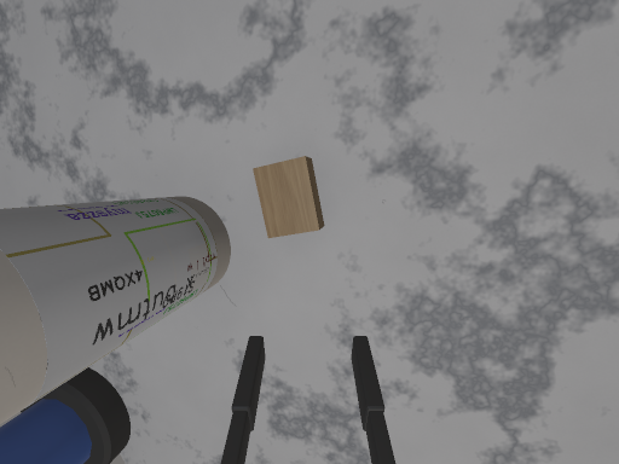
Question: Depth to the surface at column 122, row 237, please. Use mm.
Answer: 100

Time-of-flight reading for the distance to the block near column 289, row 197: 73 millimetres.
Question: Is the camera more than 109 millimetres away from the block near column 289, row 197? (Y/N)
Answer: N.

